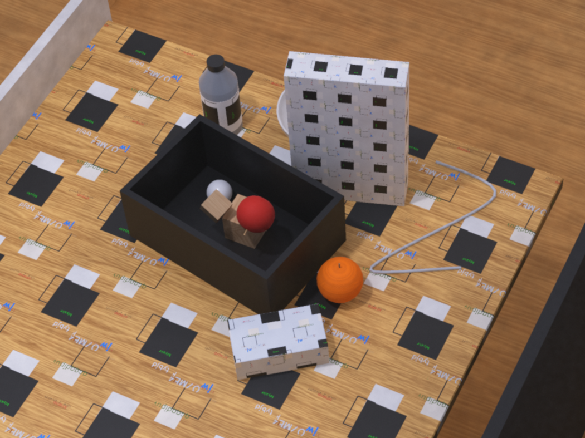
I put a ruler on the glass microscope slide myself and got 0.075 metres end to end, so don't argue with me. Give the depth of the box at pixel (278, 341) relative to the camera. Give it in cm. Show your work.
Physical size ~ 14.5 cm
Edges: (232, 350), (325, 333)
Apparent size = sqrt((325 - 232)**2 + (350 - 333)**2) = 95 px
Focal length ~ 1540 px
Depth = focal length * physical size / apparent size = 1540 * 14.5 / 95 = 235.1 cm
